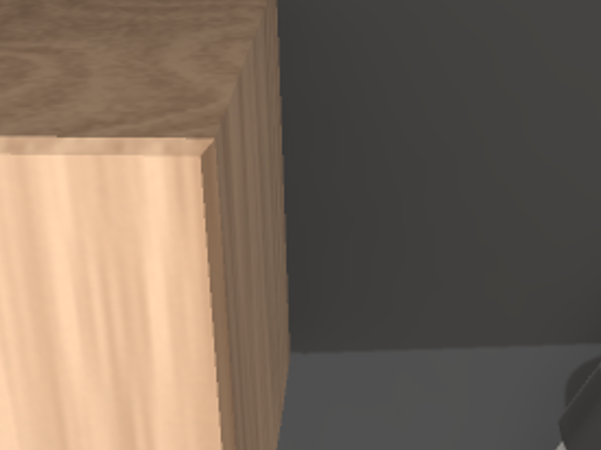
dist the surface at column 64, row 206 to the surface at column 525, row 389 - 8 centimetres
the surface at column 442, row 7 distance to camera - 12 centimetres
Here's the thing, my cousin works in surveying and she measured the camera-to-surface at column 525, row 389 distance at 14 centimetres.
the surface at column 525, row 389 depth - 14 centimetres
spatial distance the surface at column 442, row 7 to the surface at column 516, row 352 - 5 centimetres
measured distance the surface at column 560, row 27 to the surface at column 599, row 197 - 2 centimetres
